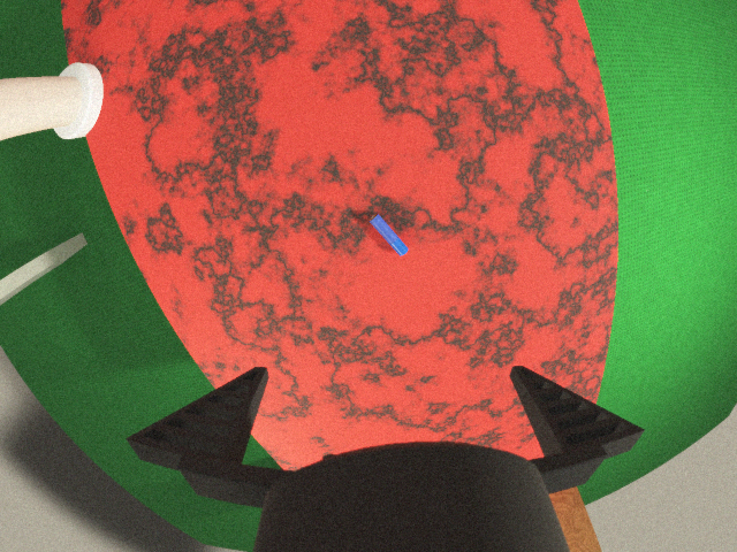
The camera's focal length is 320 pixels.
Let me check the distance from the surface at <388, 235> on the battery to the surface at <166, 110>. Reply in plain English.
Between the surface at <388, 235> on the battery and the surface at <166, 110>, the distance is 25 cm.
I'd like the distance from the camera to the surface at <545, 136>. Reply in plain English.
The camera is separated from the surface at <545, 136> by 24.5 cm.
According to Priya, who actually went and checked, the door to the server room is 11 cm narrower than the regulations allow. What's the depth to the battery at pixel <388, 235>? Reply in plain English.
The battery at pixel <388, 235> sits 28 cm from the camera.
